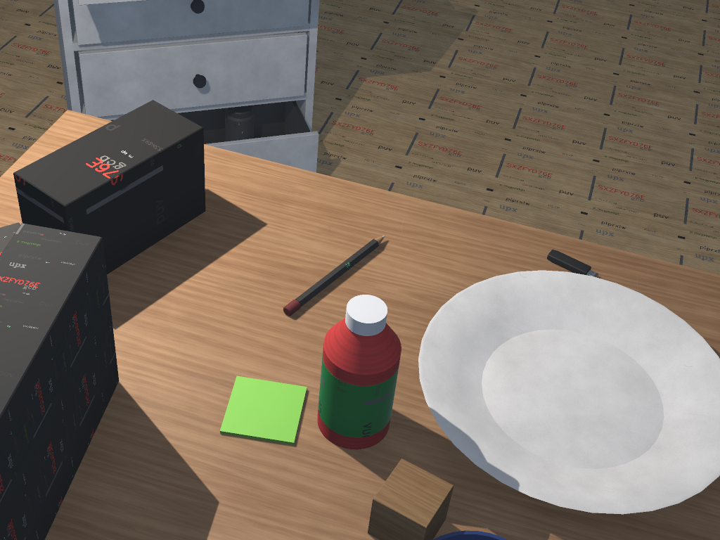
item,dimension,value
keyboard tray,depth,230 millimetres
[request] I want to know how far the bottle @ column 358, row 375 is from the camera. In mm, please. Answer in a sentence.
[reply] Along the camera's viewing axis, the bottle @ column 358, row 375 is 740 millimetres out.
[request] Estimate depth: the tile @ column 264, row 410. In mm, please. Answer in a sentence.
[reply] The tile @ column 264, row 410 is at a depth of 816 millimetres.
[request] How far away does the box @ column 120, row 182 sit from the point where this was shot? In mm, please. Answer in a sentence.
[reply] The depth at the box @ column 120, row 182 is 877 millimetres.
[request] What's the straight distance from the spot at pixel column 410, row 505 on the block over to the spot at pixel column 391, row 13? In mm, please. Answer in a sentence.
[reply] Taking depth into account, the spot at pixel column 410, row 505 on the block and the spot at pixel column 391, row 13 are 2398 millimetres apart.
